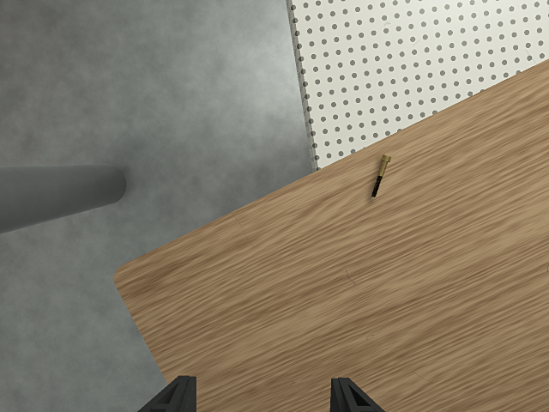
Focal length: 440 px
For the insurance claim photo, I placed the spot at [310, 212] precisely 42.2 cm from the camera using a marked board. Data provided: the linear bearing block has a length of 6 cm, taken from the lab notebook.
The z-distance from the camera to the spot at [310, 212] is 42.2 cm.
